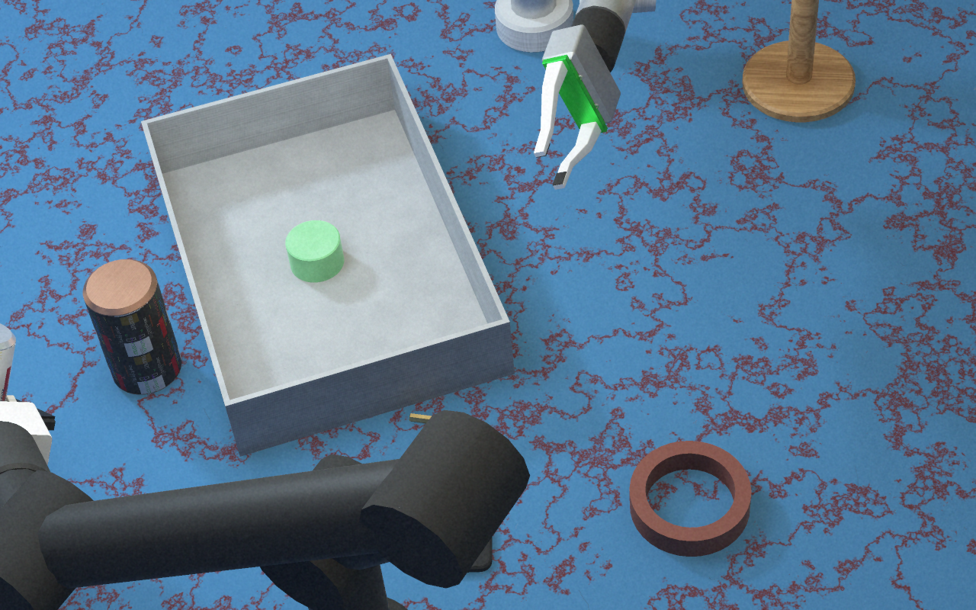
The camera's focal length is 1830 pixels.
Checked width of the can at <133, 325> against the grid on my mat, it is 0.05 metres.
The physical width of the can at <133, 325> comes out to 0.05 metres.
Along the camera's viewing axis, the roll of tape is 1.19 metres out.
